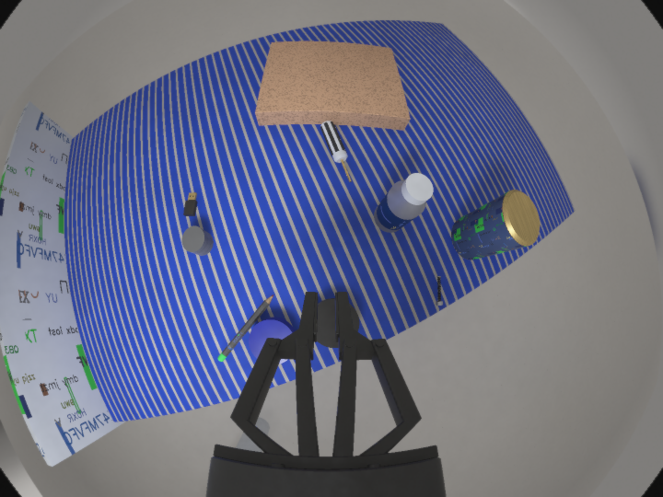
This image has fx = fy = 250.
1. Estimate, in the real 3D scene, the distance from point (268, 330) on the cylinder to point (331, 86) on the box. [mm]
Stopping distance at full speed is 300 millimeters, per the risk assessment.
358
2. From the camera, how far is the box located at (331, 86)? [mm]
326
